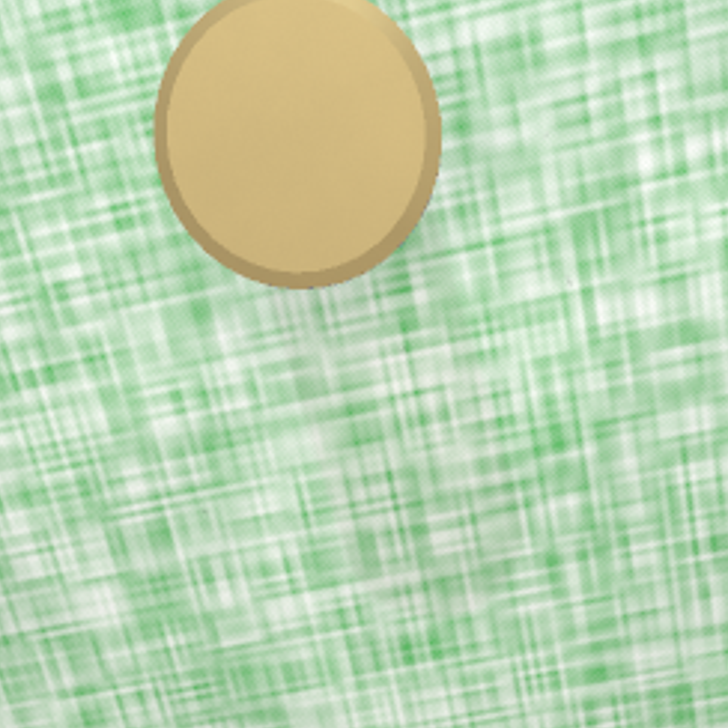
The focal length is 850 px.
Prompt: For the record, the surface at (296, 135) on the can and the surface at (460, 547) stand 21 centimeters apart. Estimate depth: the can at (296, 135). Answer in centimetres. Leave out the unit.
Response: 21.6

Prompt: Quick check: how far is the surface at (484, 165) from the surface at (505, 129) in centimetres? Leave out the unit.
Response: 1.5

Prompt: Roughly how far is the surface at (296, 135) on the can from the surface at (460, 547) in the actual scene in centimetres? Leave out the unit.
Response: 21

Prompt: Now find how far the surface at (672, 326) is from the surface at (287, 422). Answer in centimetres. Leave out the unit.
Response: 16.3

